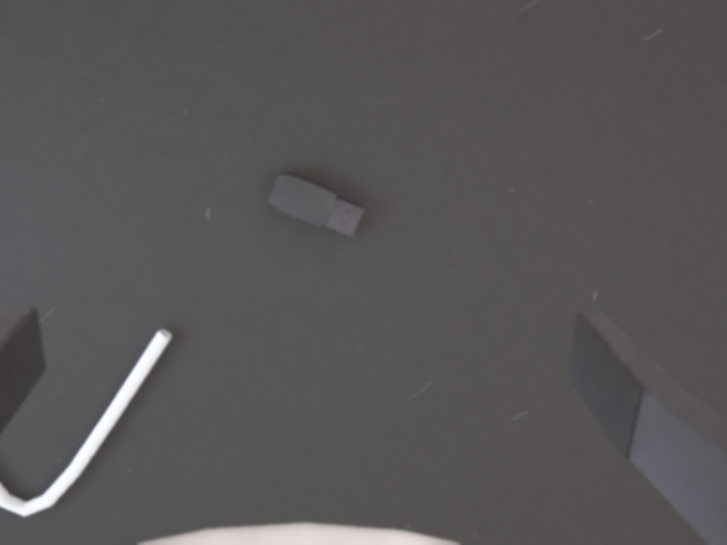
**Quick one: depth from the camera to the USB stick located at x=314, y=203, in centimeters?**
approximately 26.9 cm

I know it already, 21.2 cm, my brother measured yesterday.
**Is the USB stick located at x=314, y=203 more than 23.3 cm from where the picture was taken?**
nope

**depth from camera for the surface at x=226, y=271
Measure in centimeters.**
approximately 22.3 cm

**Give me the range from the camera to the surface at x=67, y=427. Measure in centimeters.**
approximately 23.7 cm

